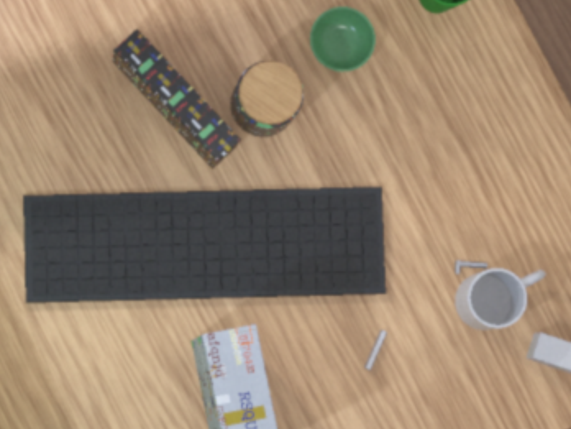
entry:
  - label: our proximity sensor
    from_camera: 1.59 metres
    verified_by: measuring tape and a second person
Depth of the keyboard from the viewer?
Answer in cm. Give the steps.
Real size: about 13.1 cm
Edges: (202, 190), (205, 299)
Size in the image = sqrt((205 - 202)^2 + (299 - 190)^2) = 109 px
Focal length: about 2210 px
Depth = focal length * real size / size in the image = 2210 * 13.1 / 109 = 265.6 cm
